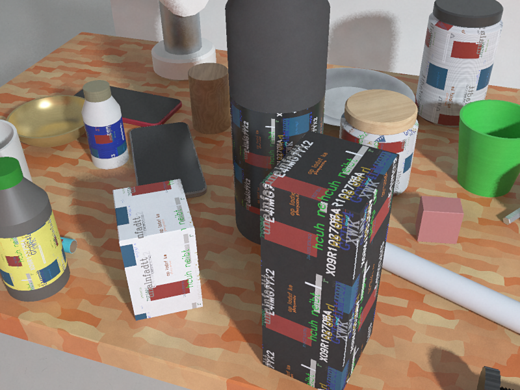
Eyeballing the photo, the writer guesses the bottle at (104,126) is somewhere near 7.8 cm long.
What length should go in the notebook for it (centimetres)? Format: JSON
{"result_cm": 10.5}
